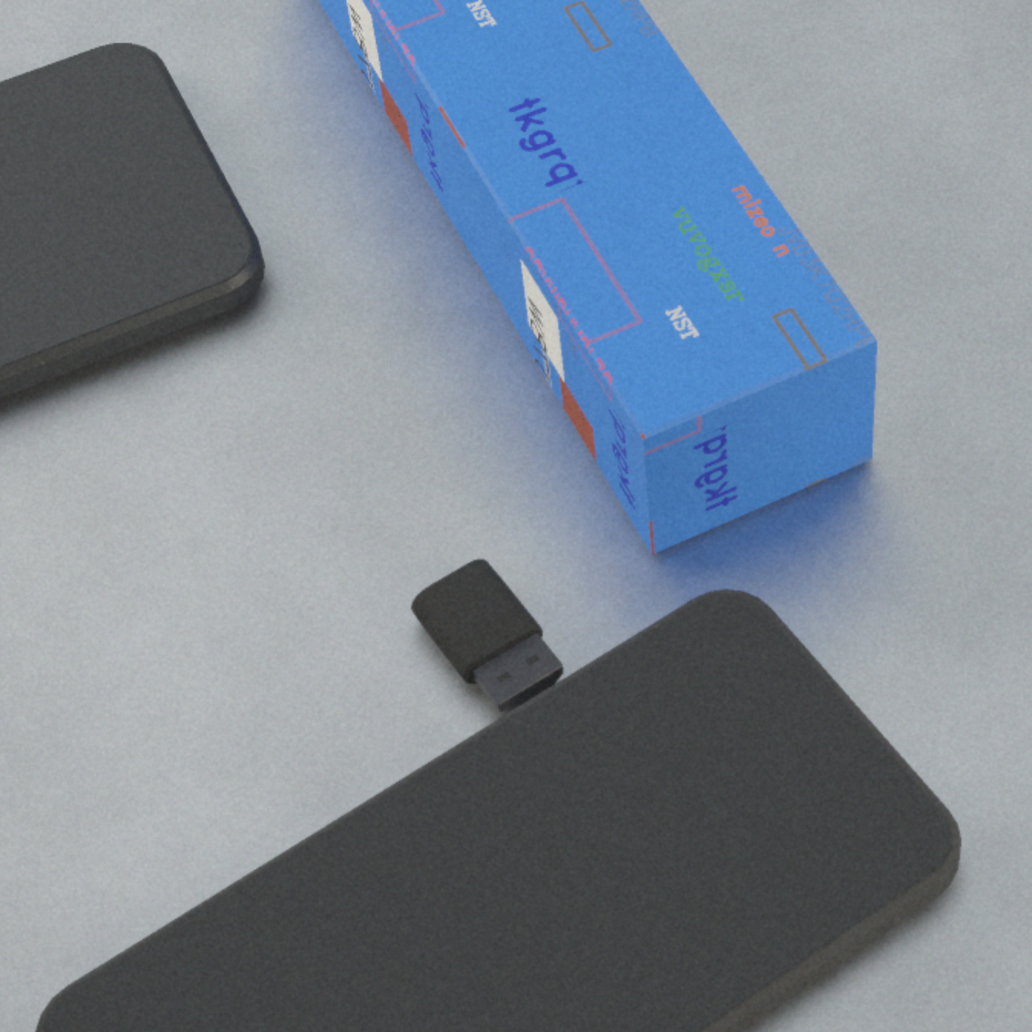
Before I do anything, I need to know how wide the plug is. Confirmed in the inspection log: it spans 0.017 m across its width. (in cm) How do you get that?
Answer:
Physical span = 1.7 cm (as stated)
No estimate is needed, so the answer is 1.7 cm.
